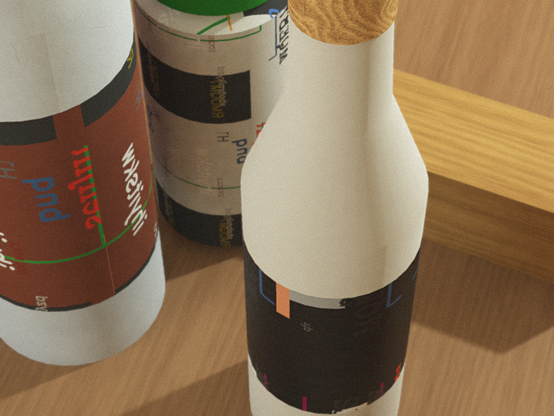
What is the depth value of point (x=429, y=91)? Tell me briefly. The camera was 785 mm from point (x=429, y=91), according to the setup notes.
Depth: 785 mm.
